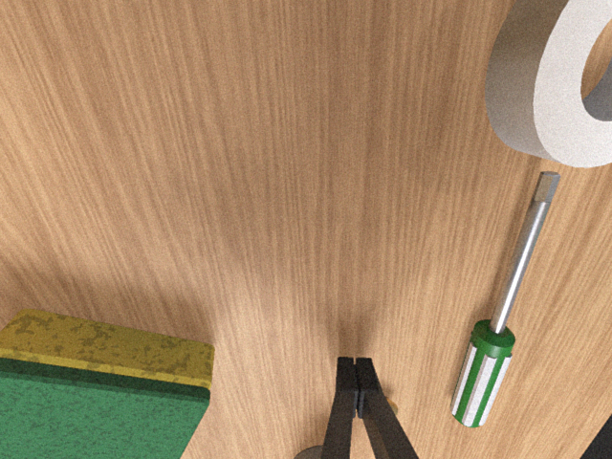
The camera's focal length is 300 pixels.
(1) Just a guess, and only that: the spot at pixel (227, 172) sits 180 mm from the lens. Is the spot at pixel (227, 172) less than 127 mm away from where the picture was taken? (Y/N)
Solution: Y
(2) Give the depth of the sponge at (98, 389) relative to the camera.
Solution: 91 mm
